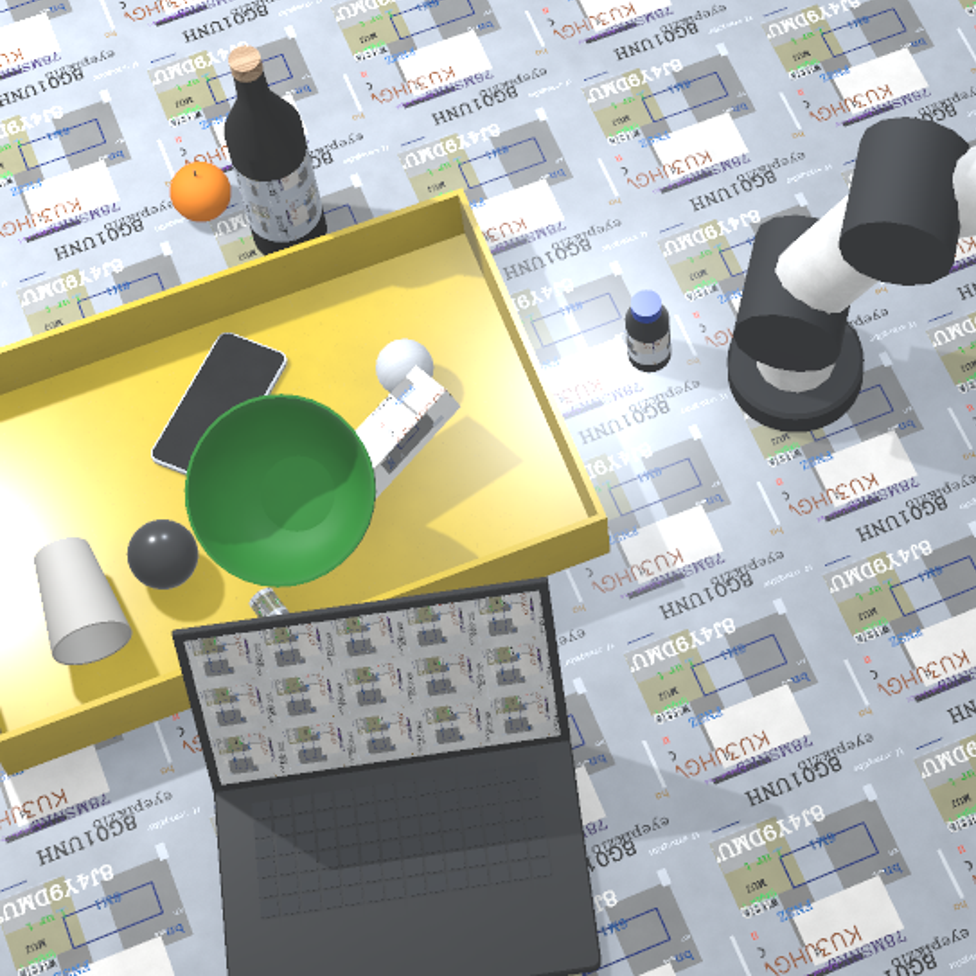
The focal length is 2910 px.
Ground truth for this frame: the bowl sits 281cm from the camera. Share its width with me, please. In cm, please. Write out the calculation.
Distance from the camera = 281.0 cm (your figure)
Edge pixels: (186, 490), (374, 490)
Size in the image = 374 - 186 = 188 px
Real size = distance from the camera × size in the image / focal length = 281.0 × 188 / 2910 = 18.2 cm
